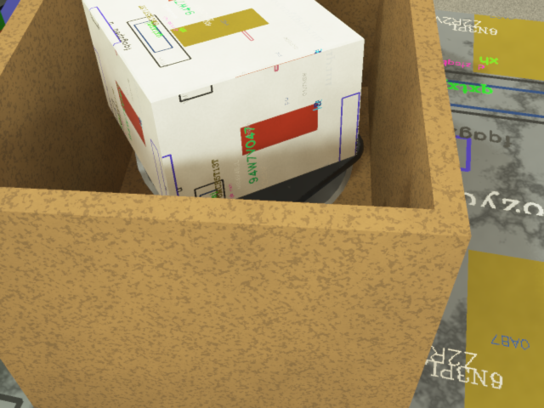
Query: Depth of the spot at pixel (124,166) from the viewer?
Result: 46.3 centimeters from the camera.
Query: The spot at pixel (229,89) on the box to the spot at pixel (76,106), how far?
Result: That's roughly 15 centimeters.
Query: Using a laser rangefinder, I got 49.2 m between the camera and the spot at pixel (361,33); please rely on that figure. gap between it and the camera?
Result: About 49.2 centimeters, going by the photo. Is 49.2 m a typo?
